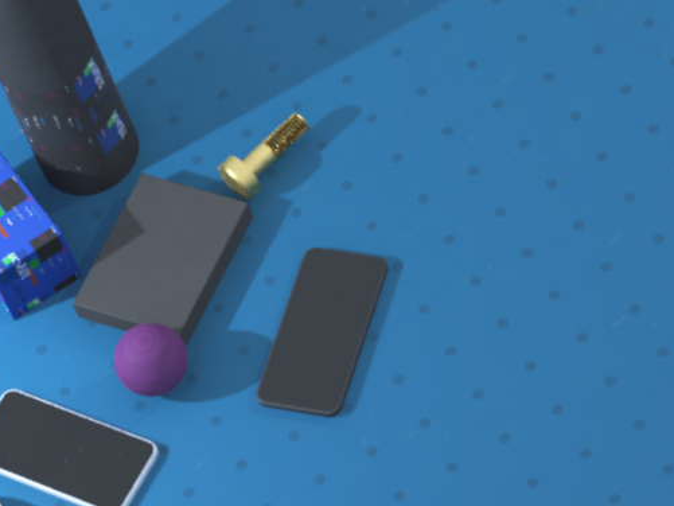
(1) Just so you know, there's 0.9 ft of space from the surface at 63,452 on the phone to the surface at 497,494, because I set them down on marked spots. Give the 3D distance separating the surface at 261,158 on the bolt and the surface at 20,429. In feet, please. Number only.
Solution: 0.8
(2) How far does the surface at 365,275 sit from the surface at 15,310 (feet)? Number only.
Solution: 0.7
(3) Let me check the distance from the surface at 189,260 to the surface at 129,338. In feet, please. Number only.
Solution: 0.3
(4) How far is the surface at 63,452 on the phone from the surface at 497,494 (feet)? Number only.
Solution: 0.9
